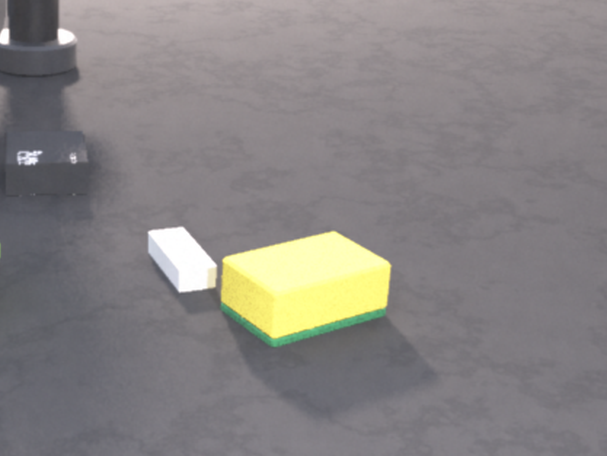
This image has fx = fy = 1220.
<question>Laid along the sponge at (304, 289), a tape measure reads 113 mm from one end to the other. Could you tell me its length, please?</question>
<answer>No need to estimate: it's 113 mm.</answer>
